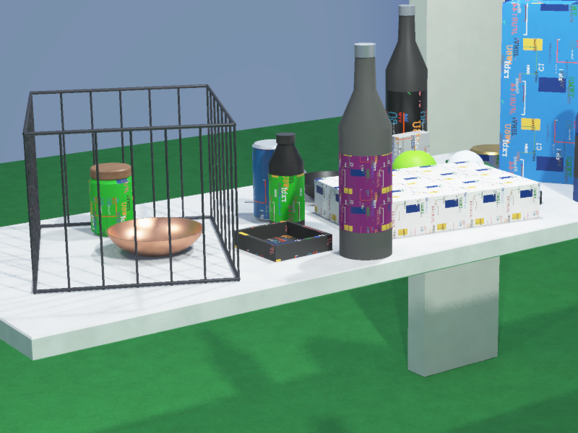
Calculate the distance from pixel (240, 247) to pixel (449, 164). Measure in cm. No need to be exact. 46
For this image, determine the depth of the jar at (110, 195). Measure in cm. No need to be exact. 204
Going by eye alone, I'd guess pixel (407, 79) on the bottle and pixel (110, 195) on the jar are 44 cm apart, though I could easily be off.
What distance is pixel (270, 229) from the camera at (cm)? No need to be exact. 203
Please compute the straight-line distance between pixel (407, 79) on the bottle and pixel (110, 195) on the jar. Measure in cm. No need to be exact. 65
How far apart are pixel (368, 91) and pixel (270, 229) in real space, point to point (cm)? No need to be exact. 28
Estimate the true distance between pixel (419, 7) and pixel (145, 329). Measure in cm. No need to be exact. 192
